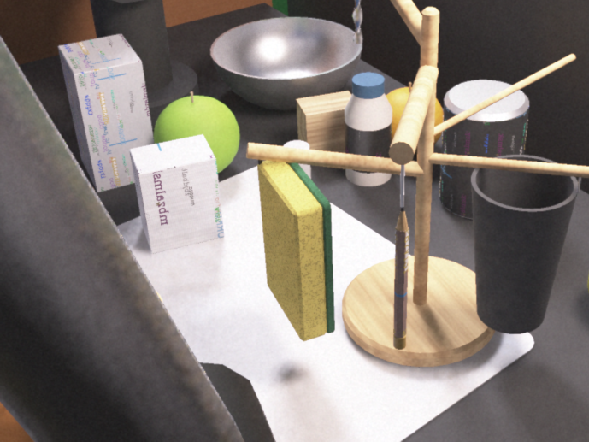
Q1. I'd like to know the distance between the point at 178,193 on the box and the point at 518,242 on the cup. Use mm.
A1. 310 mm.

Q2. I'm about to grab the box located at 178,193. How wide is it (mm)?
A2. 67 mm.

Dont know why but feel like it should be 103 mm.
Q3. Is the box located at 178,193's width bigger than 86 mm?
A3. Nope.

